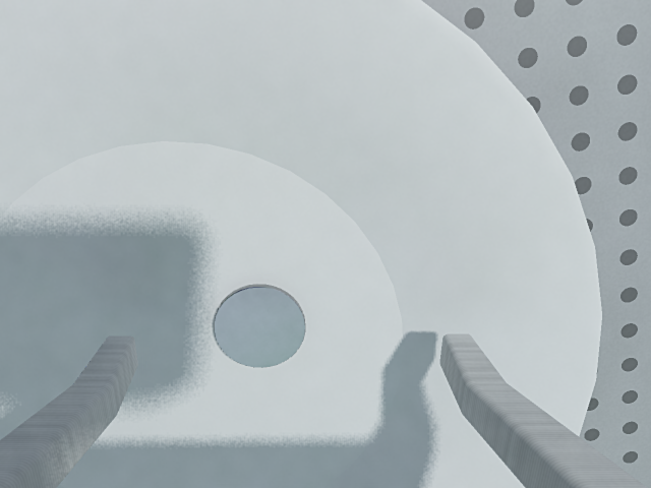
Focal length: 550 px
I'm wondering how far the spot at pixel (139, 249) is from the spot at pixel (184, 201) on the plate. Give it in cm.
1.8
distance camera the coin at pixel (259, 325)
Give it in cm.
14.8
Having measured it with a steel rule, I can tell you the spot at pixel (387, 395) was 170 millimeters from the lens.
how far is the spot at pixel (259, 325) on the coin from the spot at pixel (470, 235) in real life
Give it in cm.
6.2
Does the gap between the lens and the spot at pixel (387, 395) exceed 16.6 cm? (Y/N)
Y
